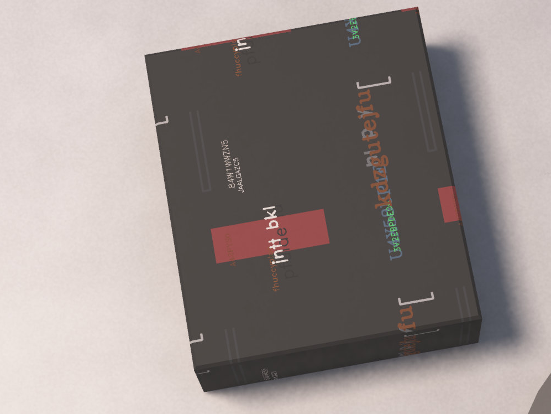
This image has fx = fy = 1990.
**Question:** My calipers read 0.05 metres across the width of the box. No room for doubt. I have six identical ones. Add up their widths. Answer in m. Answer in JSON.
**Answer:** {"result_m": 0.3}

